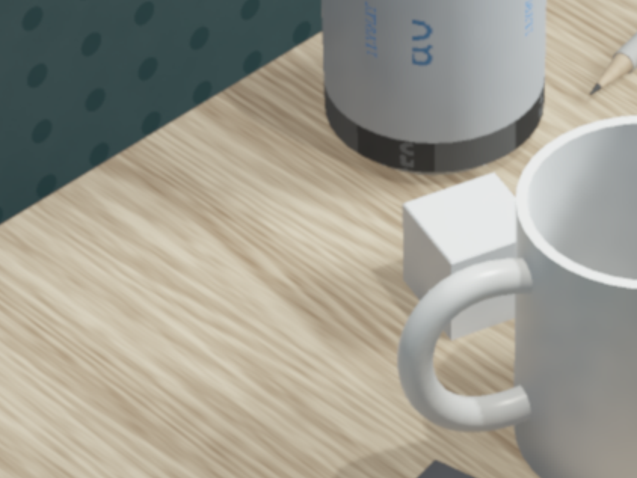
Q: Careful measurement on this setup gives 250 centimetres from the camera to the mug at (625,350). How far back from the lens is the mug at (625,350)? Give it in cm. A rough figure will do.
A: 250 centimetres.
